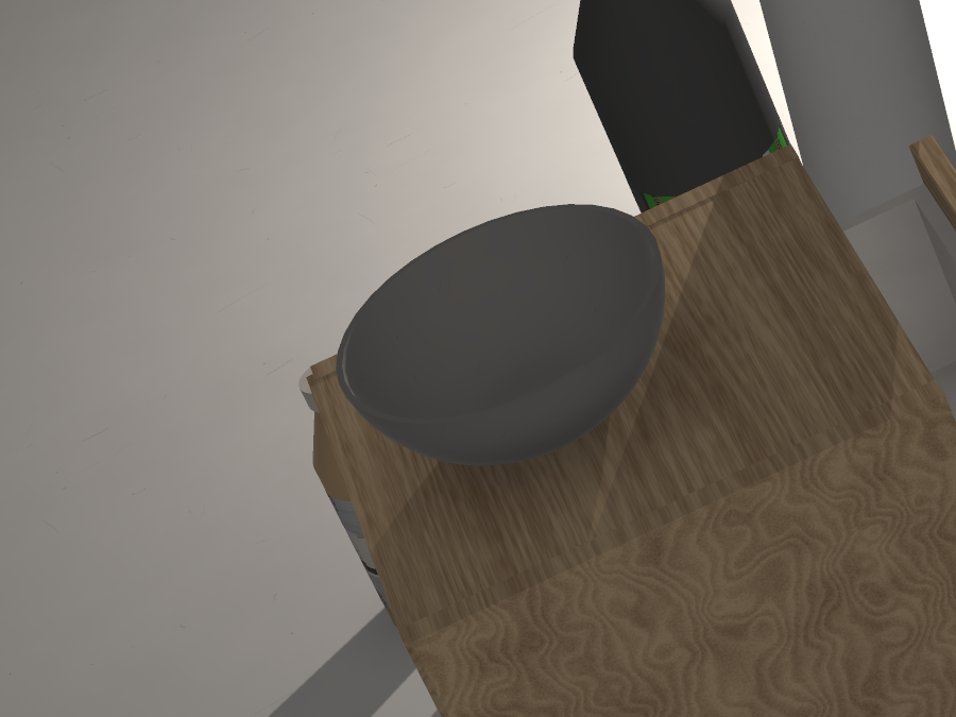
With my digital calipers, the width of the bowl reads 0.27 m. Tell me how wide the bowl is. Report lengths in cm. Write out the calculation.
Physical span = 27.0 cm (from the question)
Answer: 27.0 cm
